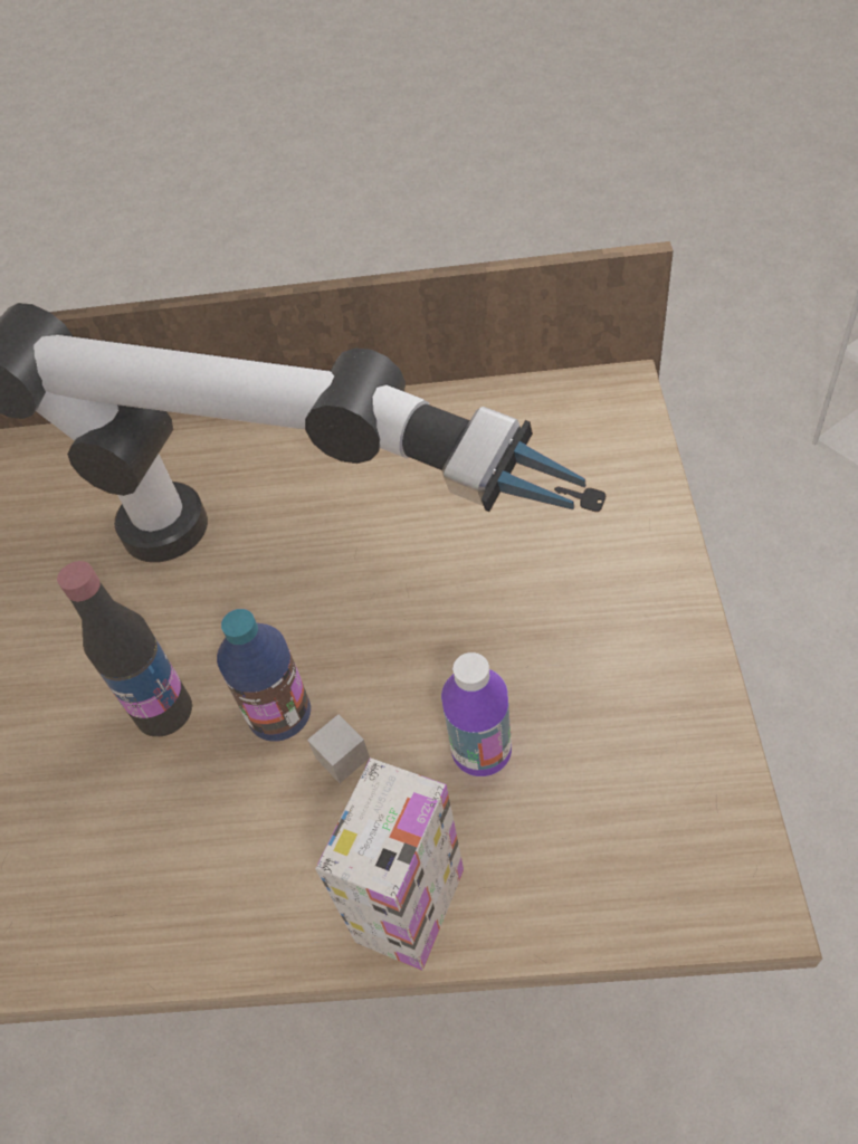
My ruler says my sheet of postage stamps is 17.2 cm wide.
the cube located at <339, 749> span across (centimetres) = 4.3
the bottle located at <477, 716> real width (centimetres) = 5.6
